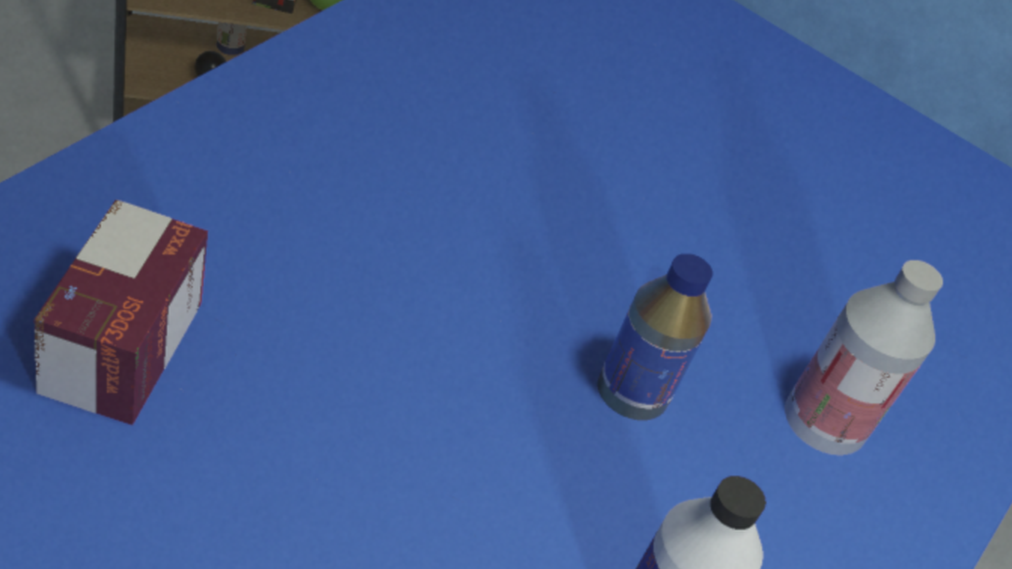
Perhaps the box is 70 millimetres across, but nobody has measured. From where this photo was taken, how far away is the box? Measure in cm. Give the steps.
True size ≈ 9.4 cm
Opposite edges: (62, 278), (178, 343)
Apparent size = √((178 − 62)² + (343 − 278)²) = 133 px
Focal length ≈ 1340 px
Depth = focal length × true size ÷ apparent size = 1340 × 9.4 ÷ 133 = 94.7 cm
